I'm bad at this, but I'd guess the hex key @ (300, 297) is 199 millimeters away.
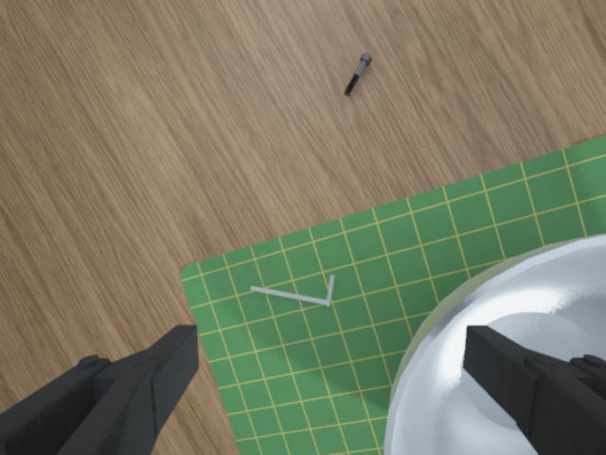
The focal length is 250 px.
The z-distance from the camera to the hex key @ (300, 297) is 169 millimeters.
